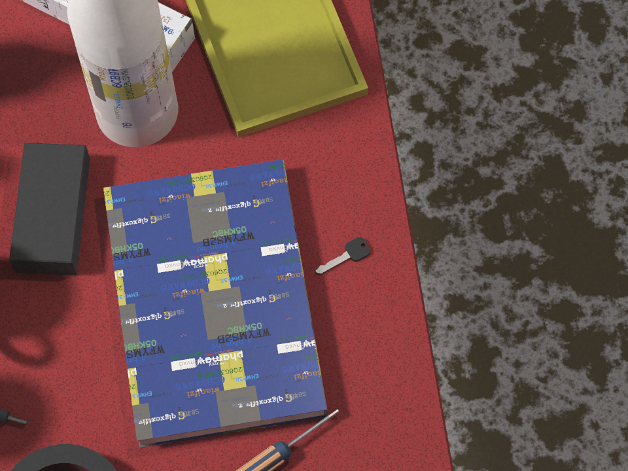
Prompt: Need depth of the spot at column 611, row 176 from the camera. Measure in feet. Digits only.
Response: 8.8

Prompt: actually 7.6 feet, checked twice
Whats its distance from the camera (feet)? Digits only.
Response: 7.6

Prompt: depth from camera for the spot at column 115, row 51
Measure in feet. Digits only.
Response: 4.5

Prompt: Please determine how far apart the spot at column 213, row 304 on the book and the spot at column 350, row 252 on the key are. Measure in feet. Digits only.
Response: 0.4

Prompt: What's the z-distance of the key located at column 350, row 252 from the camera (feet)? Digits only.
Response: 4.8

